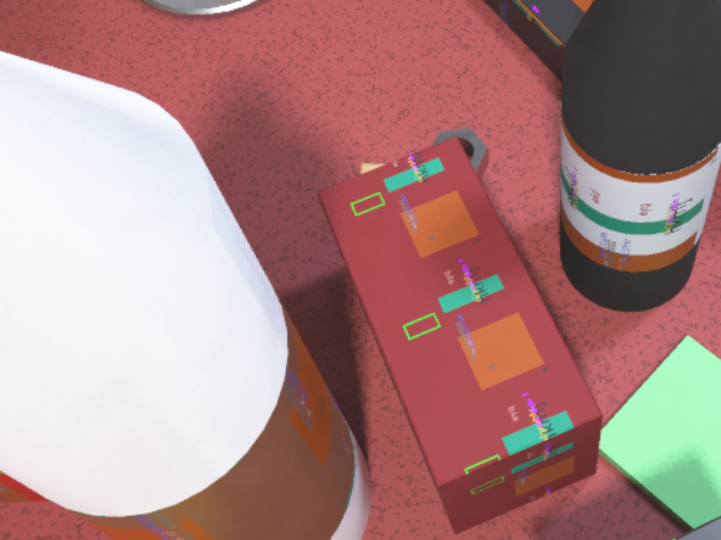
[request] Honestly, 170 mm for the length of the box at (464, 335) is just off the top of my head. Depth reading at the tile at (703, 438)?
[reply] 409 mm
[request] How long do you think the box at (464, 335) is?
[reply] 146 mm
